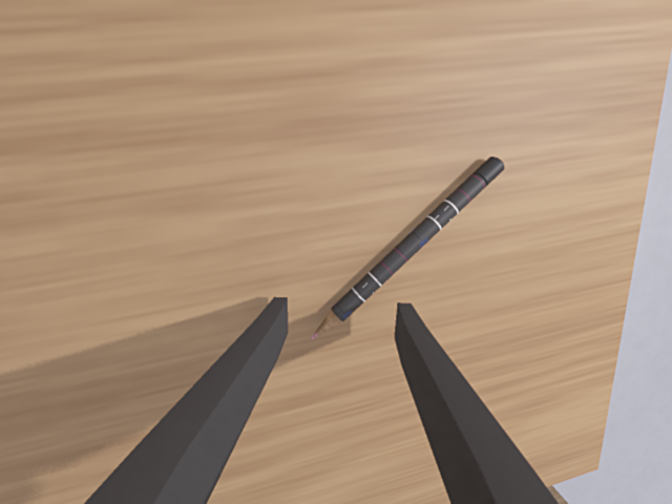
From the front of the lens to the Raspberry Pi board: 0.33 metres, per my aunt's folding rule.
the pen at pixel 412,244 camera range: 0.15 metres.
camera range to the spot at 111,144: 0.12 metres.
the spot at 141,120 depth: 0.12 metres.
